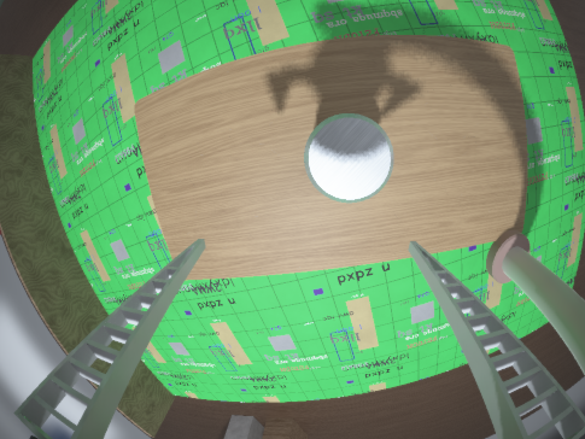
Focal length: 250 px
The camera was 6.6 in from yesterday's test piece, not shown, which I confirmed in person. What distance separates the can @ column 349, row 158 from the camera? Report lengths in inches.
7.3 in
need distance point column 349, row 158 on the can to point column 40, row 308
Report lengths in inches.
24.6 in
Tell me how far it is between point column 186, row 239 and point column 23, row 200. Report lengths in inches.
17 in
